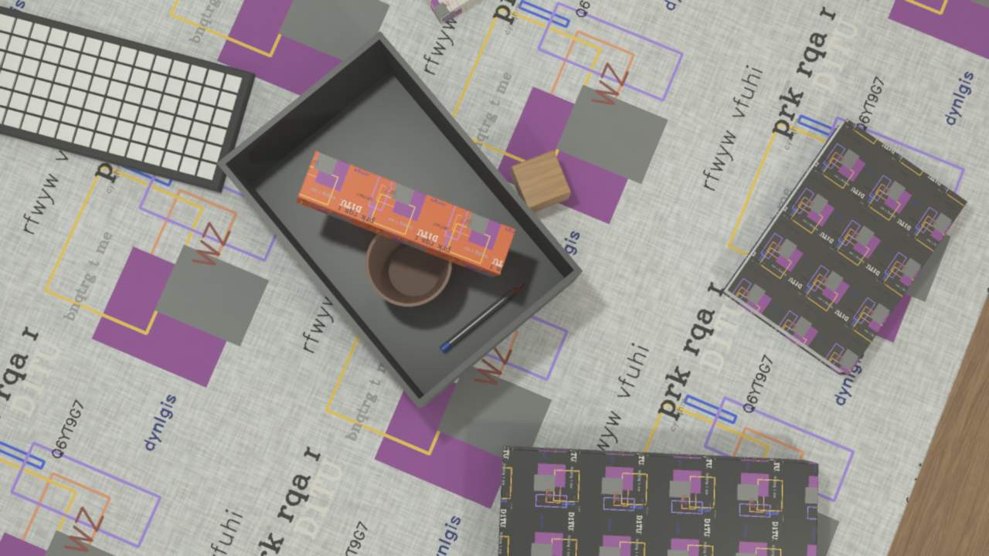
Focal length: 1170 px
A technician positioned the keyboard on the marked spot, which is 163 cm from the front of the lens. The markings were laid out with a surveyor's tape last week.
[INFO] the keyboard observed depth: 163 cm
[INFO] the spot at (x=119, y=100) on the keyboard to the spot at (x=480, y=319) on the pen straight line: 59 cm
